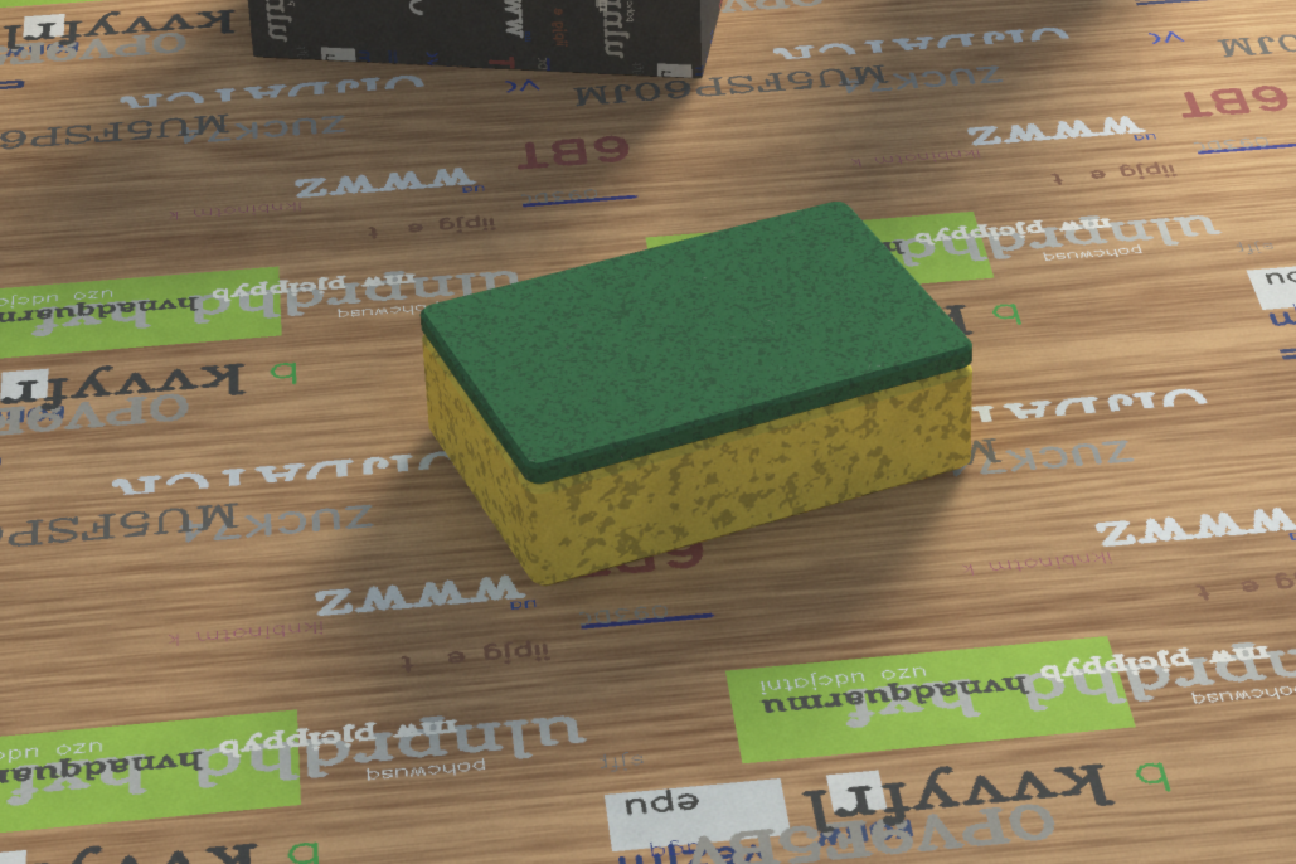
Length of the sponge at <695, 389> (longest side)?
12.3 centimetres
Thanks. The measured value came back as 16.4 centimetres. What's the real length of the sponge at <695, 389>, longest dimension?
16.4 centimetres
